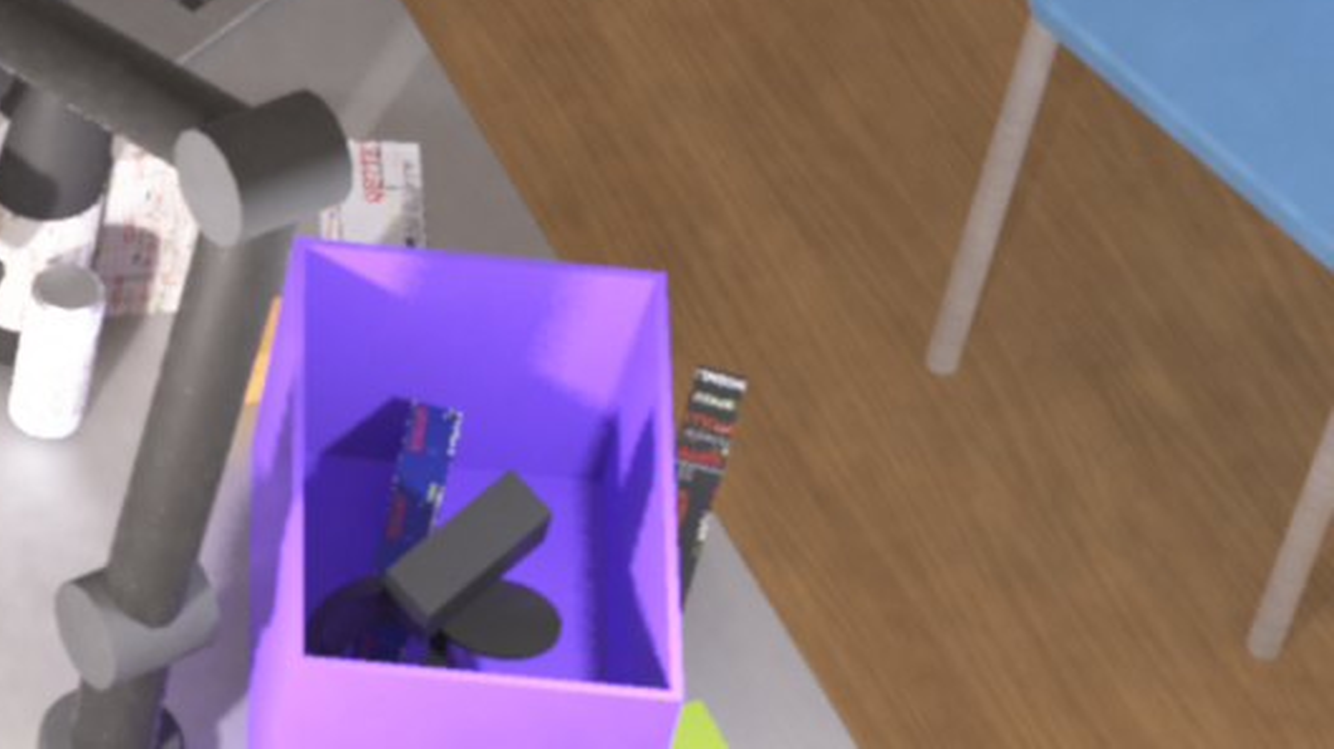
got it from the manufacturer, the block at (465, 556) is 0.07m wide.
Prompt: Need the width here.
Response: The block at (465, 556) has a width of 0.07m.

